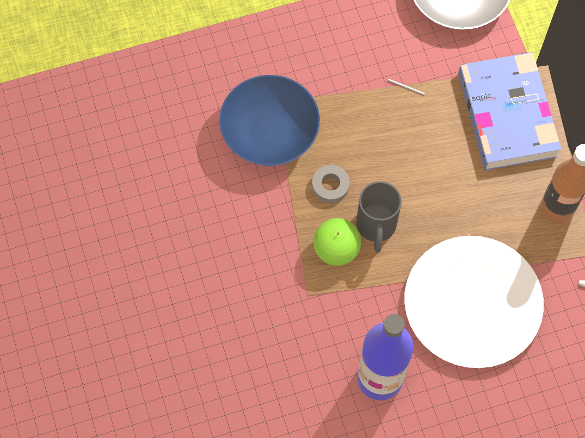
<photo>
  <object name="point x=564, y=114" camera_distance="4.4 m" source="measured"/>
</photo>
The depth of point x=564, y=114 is 4.4 m.
